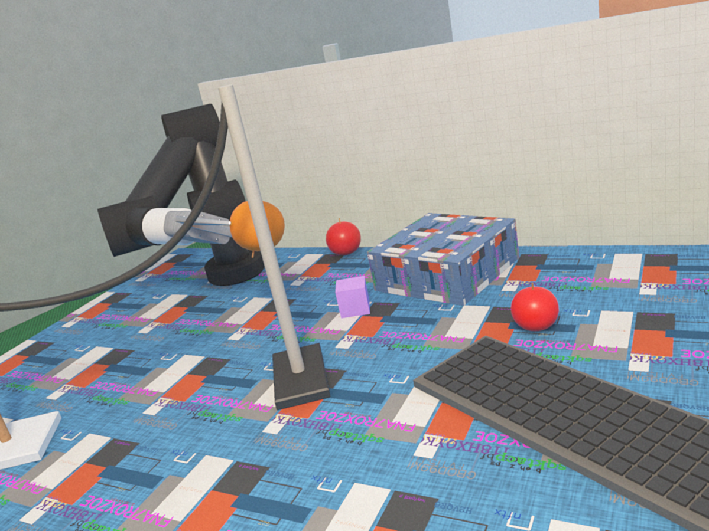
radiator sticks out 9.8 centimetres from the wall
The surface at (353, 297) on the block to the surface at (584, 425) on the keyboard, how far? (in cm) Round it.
43
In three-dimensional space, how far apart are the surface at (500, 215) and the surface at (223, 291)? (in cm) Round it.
61
